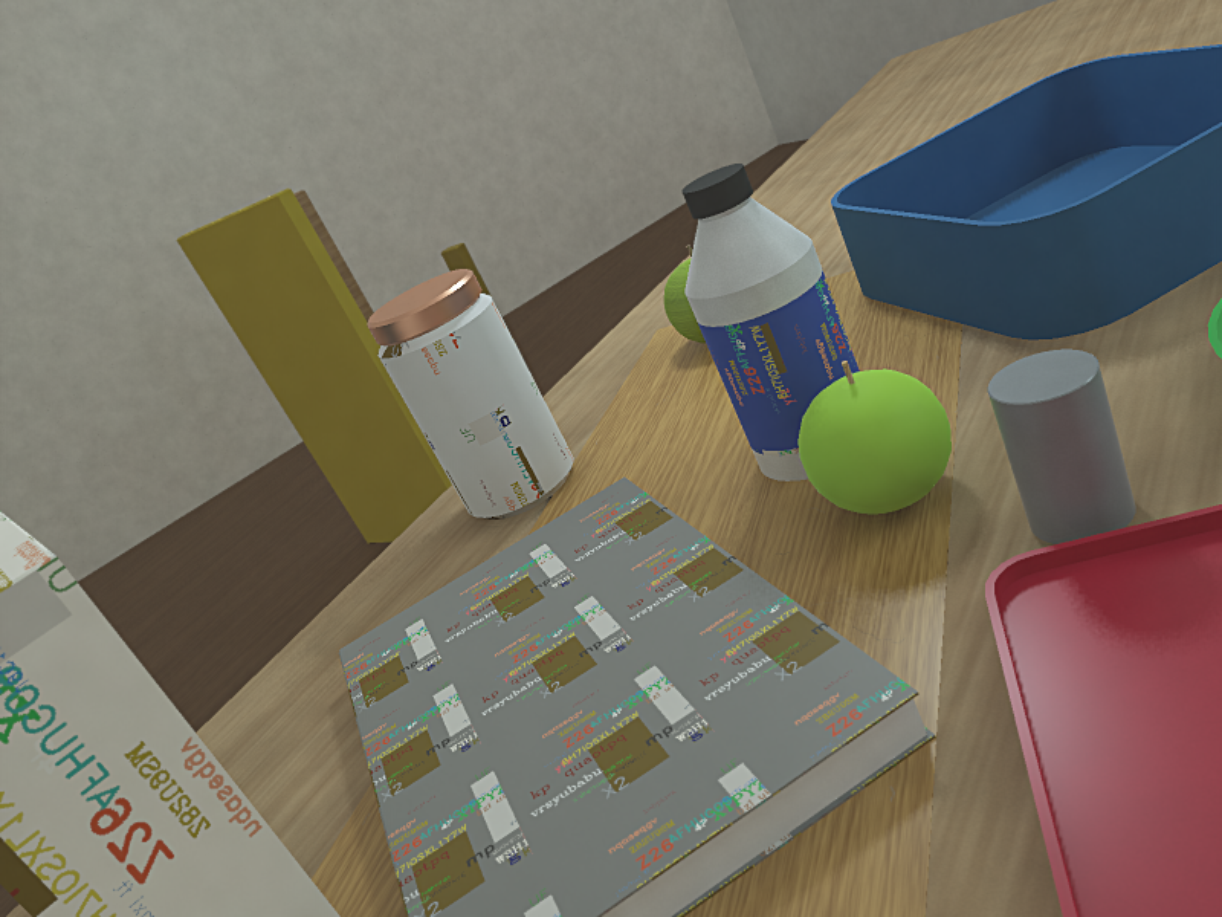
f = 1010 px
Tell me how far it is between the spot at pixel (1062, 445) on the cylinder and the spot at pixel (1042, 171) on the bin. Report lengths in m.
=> 0.435 m.
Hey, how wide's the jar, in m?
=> 0.07 m.
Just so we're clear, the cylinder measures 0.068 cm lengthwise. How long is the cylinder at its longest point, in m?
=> 0.068 cm can't be right. It looks like about 0.068 m.
